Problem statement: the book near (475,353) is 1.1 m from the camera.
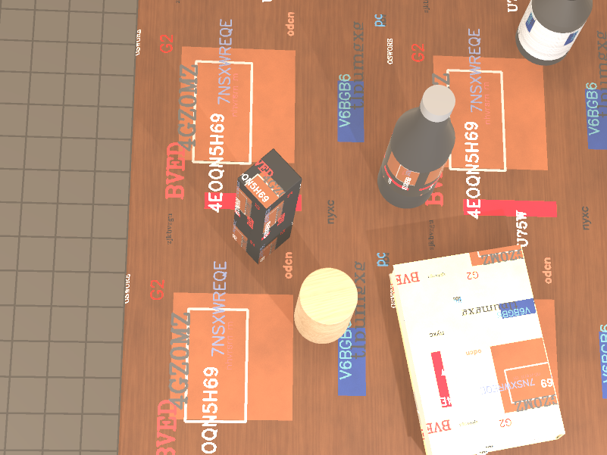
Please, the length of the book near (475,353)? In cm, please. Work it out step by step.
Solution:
Depth ~ 110.0 cm (from the question)
Endpoints: (456, 255), (496, 450)
Span in pixels = sqrt((496 - 456)**2 + (450 - 255)**2) = 199 px
Focal length ~ 1550 px
True span = depth * span in pixels / focal length = 110.0 * 199 / 1550 = 14.1 cm
